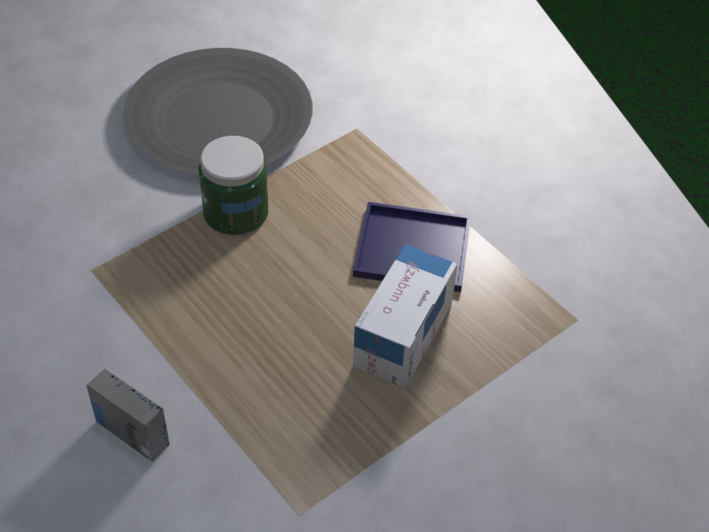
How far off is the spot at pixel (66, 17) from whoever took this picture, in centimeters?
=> The spot at pixel (66, 17) is at a depth of 168 cm.
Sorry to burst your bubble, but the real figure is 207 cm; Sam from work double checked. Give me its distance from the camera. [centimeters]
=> In camera coordinates, the spot at pixel (66, 17) has a depth of 207 cm.
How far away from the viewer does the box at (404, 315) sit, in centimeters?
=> The z-distance from the camera to the box at (404, 315) is 153 cm.
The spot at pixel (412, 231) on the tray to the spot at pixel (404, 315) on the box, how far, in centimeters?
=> The vector from the spot at pixel (412, 231) on the tray to the spot at pixel (404, 315) on the box has a length of 25 cm.
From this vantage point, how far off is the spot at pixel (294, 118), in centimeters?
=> The depth of the spot at pixel (294, 118) is 189 cm.
